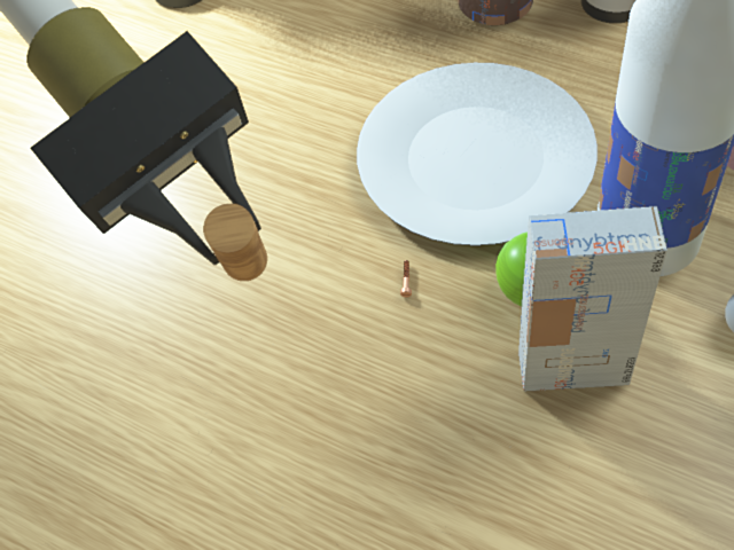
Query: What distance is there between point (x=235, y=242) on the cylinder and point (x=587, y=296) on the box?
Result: 236 mm
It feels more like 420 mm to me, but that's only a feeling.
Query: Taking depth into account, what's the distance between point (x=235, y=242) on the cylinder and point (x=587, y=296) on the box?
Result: 236 mm
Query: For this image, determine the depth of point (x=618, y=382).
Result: 752 mm
